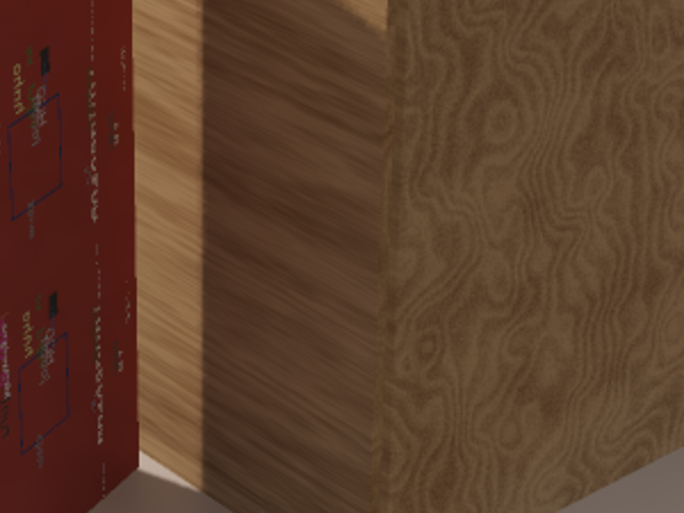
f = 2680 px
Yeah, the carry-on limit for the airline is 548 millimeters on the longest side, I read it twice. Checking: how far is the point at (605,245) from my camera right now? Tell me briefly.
About 695 millimeters from the camera.
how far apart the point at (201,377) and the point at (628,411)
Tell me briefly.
Straight line: 117 millimeters.
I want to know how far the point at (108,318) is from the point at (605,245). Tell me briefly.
approx 131 millimeters
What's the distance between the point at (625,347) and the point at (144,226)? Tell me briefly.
Close to 132 millimeters.
